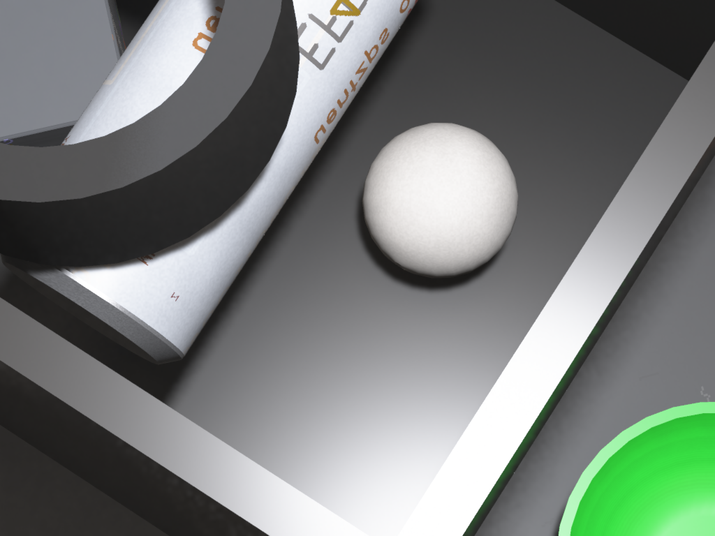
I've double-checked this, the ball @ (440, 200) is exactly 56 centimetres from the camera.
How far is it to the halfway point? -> 28 centimetres
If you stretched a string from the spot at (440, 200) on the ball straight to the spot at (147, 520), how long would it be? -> approx. 11.9 centimetres
